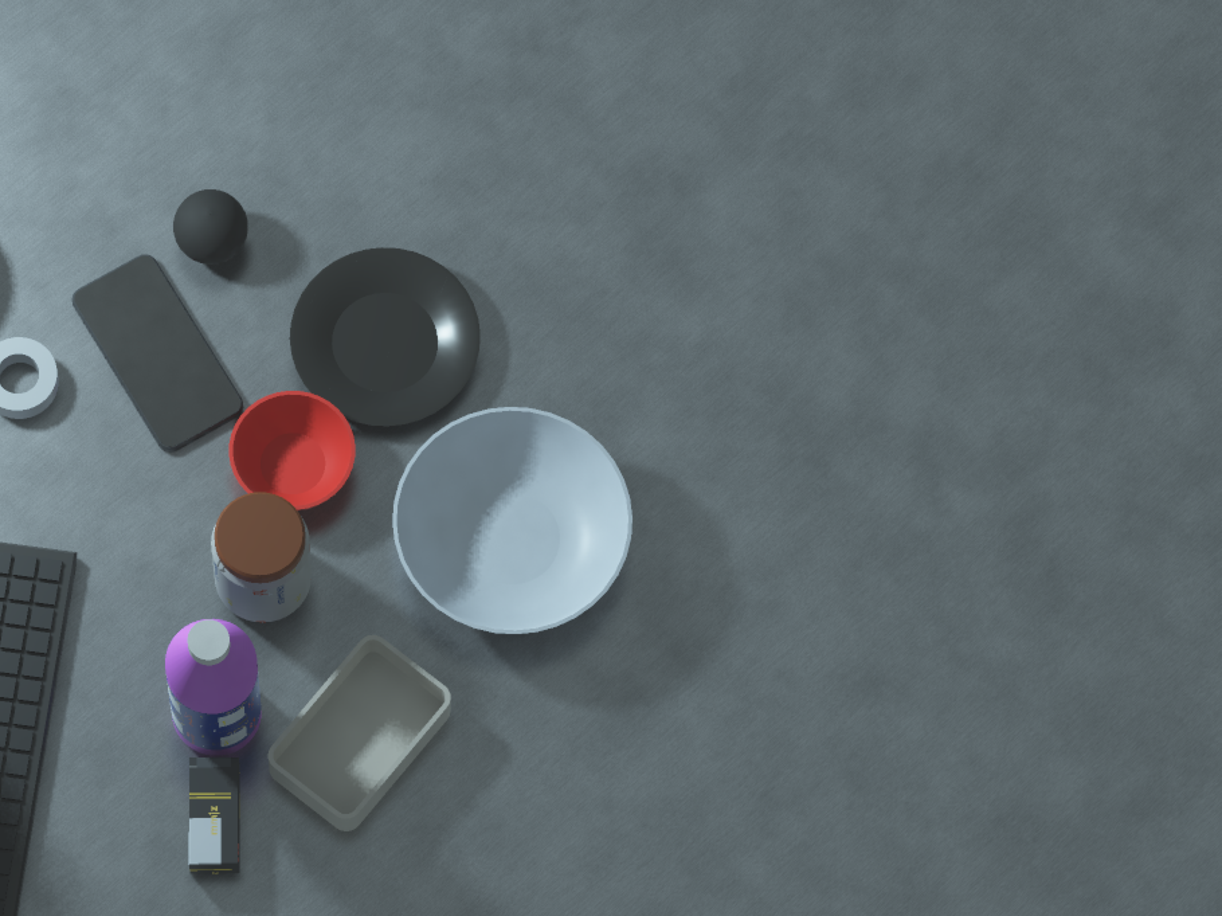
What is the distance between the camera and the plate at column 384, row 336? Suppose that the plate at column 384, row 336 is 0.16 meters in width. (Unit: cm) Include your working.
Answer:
Actual size ≈ 16.0 cm (given)
Edge pixels: (309, 282), (461, 388)
Apparent size = √((461 - 309)² + (388 - 282)²) = 185 px
Focal length ≈ 5710 px
Depth = focal length · actual size / apparent size = 5710 · 16.0 / 185 = 493.8 cm
